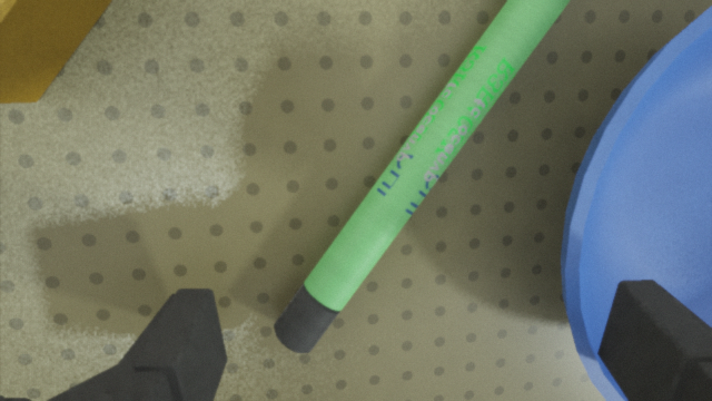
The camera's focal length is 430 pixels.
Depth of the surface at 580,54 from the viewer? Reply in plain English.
Somewhere near 10 cm.
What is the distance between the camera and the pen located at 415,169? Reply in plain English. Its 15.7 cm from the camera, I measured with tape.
The stated value is 15.7 cm.
